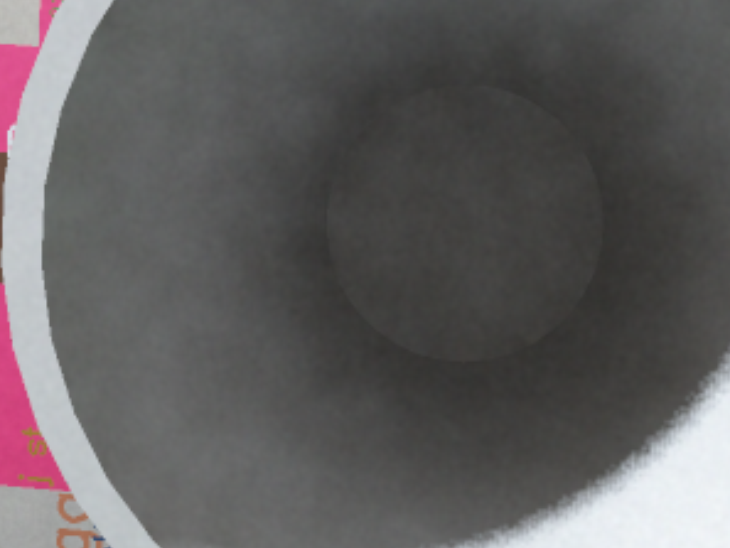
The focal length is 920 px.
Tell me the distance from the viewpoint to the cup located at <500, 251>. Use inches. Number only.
5.8

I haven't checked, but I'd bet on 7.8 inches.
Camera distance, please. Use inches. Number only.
5.8

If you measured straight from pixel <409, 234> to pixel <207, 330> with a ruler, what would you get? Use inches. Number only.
2.3

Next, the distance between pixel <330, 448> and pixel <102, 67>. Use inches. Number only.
2

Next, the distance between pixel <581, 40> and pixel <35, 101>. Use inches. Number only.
2.6

